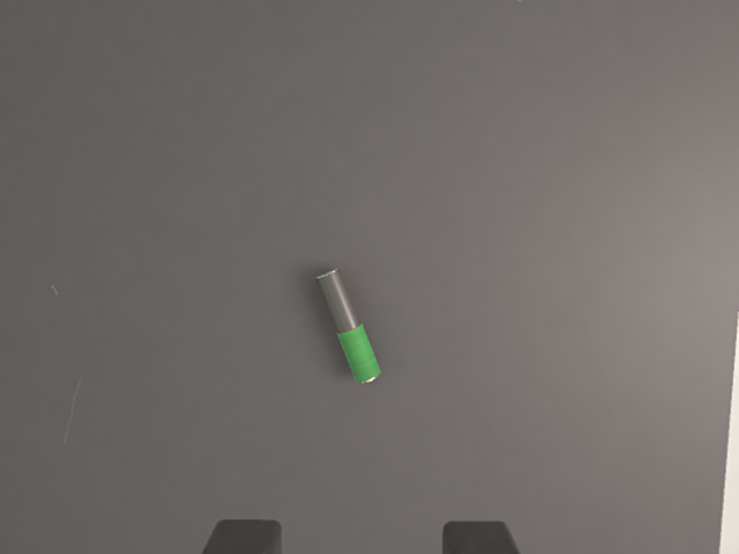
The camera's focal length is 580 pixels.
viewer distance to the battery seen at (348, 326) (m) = 0.221
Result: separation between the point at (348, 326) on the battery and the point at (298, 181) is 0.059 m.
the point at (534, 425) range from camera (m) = 0.238
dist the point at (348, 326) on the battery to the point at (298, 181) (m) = 0.059
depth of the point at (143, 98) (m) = 0.222
